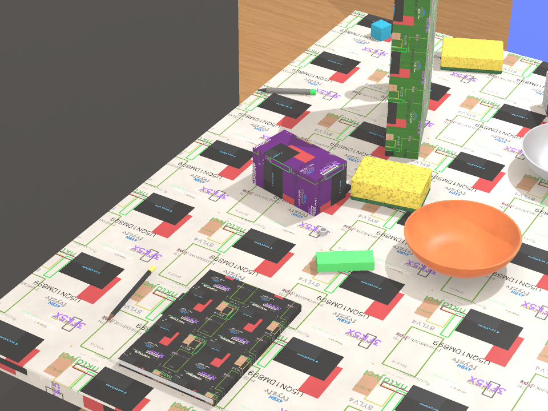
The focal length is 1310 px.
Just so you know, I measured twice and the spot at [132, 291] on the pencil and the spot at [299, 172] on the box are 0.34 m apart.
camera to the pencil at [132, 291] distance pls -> 1.92 m
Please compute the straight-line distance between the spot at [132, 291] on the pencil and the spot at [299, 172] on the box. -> 0.34 m
